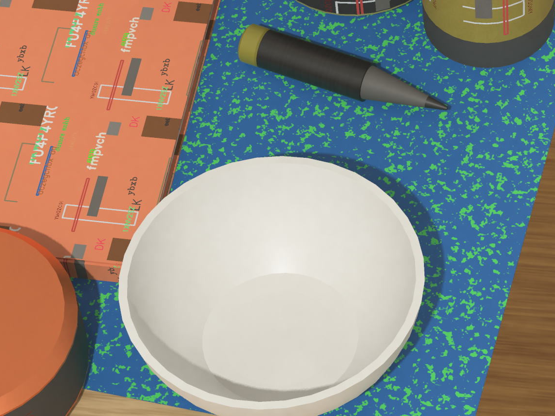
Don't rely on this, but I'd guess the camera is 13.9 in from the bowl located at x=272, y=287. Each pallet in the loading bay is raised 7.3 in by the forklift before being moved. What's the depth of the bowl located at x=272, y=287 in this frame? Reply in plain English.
That's 36.6 in.
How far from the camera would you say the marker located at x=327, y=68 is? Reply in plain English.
Around 38.4 in.
